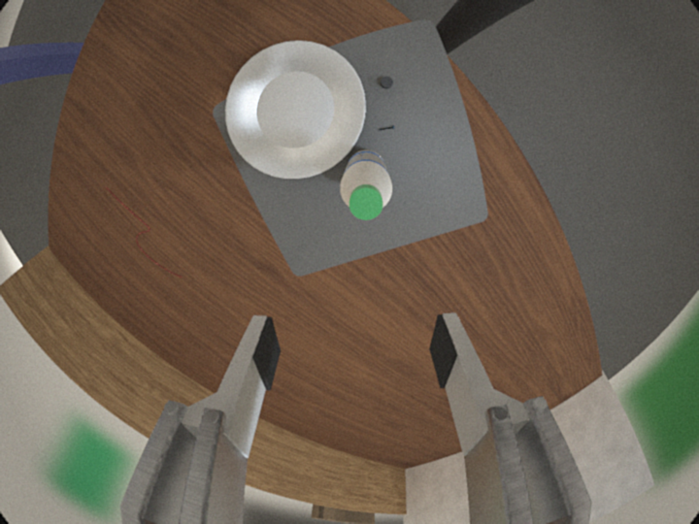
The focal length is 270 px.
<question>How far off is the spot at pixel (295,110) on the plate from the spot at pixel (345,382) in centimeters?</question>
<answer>62.1 cm</answer>
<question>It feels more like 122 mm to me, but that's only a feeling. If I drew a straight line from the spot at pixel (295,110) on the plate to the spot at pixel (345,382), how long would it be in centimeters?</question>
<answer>62.1 cm</answer>
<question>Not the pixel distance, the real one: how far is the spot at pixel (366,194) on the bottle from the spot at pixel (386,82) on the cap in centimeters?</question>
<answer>19.3 cm</answer>
